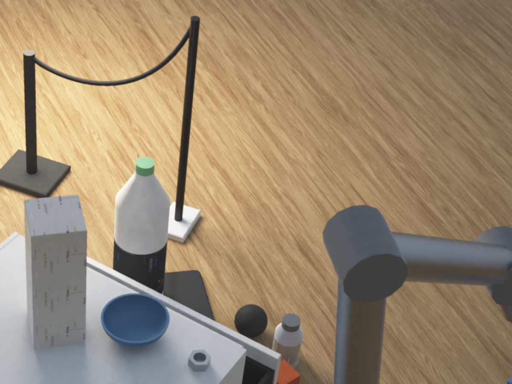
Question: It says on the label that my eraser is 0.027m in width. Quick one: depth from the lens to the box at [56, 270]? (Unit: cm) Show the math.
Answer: Real size ≈ 7.7 cm
Edges: (26, 272), (86, 271)
Size in pixels = sqrt((86 - 26)^2 + (272 - 271)^2) = 60 px
Focal length ≈ 1130 px
Depth = focal length * real size / size in pixels = 1130 * 7.7 / 60 = 145.0 cm
